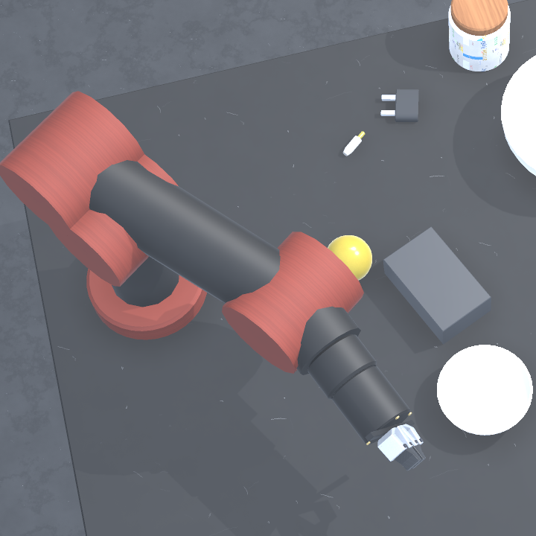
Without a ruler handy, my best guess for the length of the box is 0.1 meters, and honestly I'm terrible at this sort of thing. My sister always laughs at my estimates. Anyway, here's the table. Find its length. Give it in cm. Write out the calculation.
Distance from the camera ≈ 206.8 cm
Endpoints: (404, 245), (470, 324)
Size in the image = √((470 − 404)² + (324 − 245)²) = 103 px
Focal length ≈ 1750 px
Physical size = distance from the camera × size in the image ÷ focal length = 206.8 × 103 ÷ 1750 = 12.2 cm
